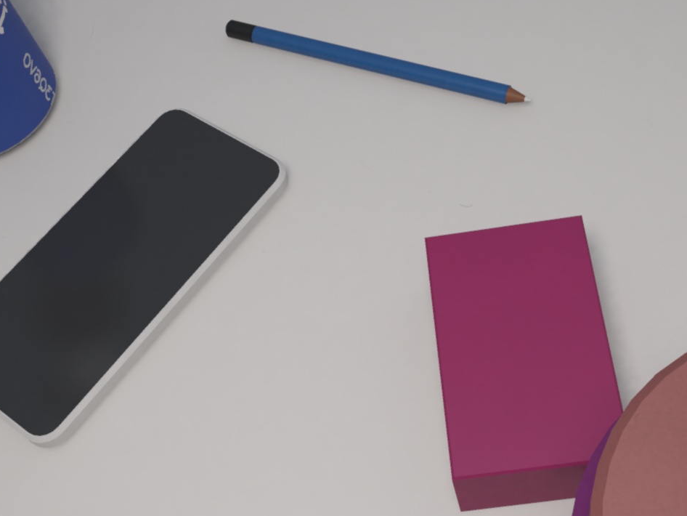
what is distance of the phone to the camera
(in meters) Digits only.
0.383
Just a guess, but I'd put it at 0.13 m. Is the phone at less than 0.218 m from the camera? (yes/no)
No
